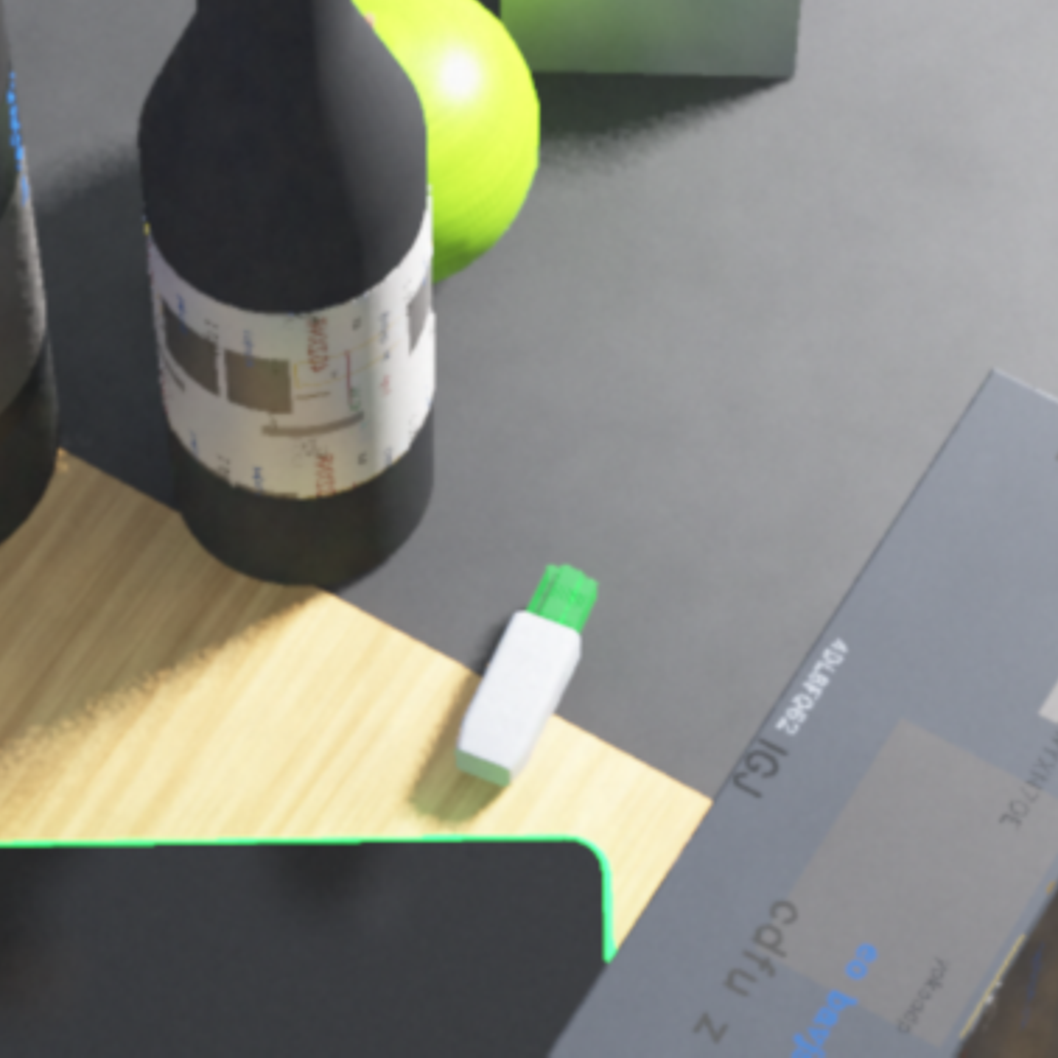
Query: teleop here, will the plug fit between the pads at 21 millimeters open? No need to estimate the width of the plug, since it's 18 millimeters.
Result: yes
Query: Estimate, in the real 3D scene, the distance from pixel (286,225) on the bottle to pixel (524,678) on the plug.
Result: Straight line: 155 millimeters.
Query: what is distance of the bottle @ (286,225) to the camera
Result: The camera is 1150 millimeters from the bottle @ (286,225).
